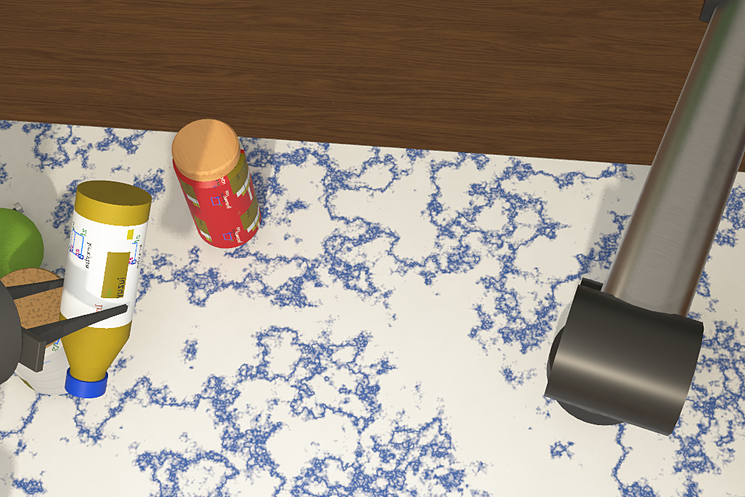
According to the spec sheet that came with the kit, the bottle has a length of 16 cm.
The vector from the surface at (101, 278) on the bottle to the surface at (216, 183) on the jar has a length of 21.9 cm.
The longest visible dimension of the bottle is 16 cm.
